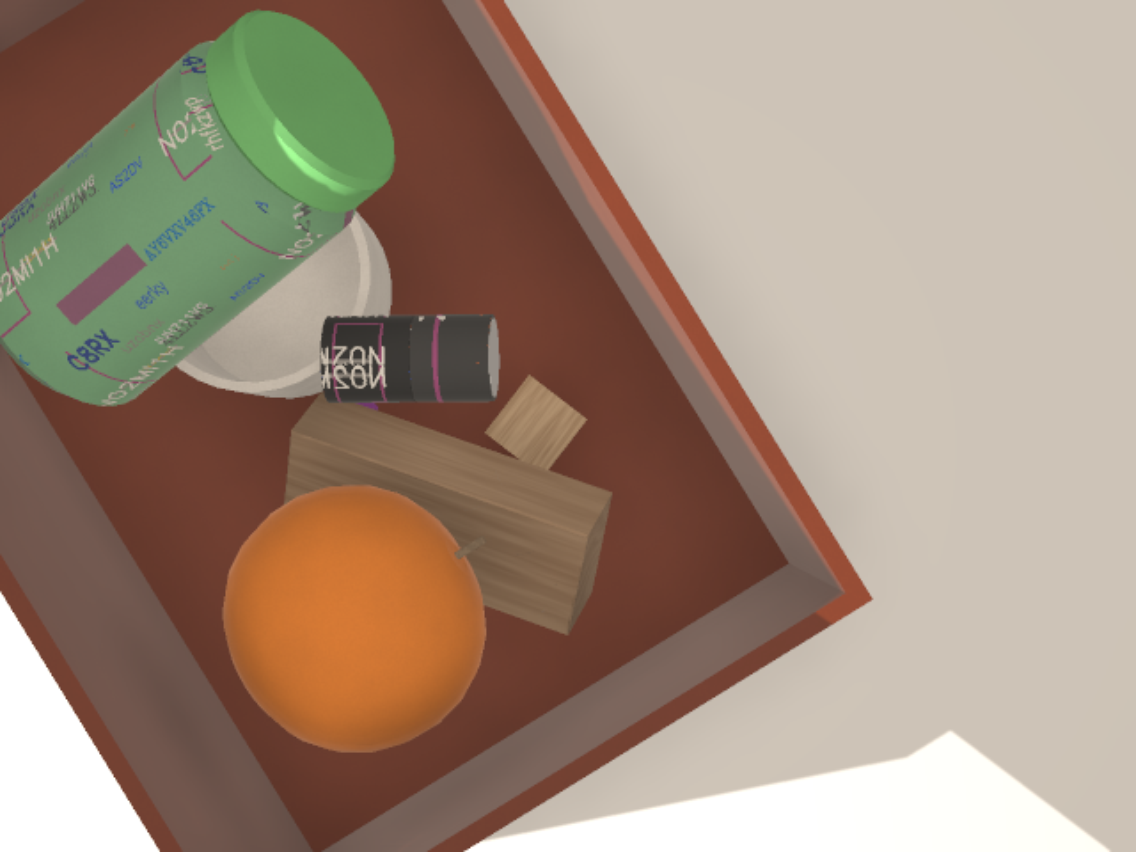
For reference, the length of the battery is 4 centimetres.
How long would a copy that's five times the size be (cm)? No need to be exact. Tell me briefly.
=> Going by the figure you gave, it's 20 centimetres.
